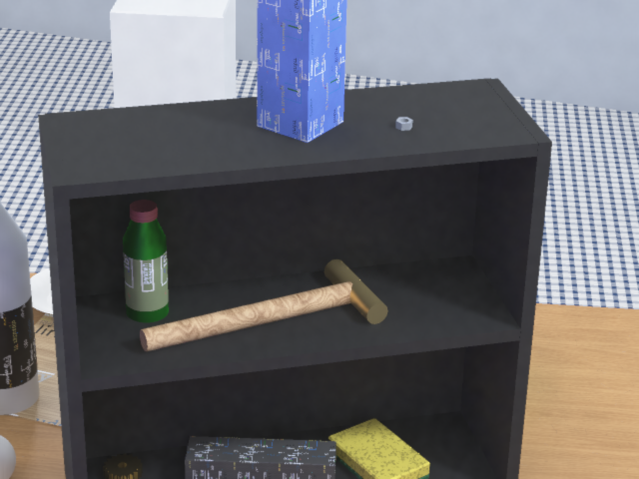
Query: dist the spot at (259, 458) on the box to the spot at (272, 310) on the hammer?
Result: 0.21m
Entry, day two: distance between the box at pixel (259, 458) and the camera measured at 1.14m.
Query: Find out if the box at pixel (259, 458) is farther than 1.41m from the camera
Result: no
